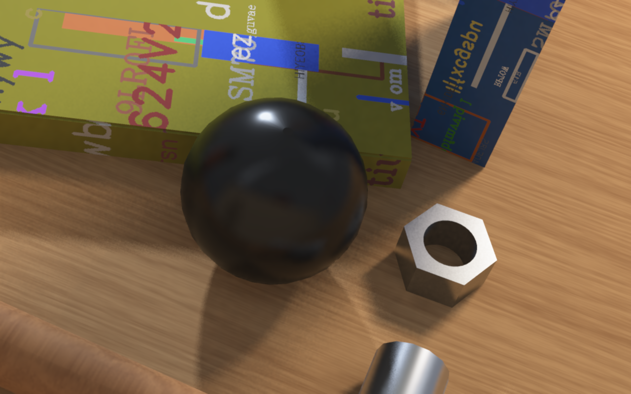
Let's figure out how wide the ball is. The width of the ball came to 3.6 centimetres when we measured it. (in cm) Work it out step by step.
True size ~ 3.6 cm (from the question)
So the width is 3.6 cm.
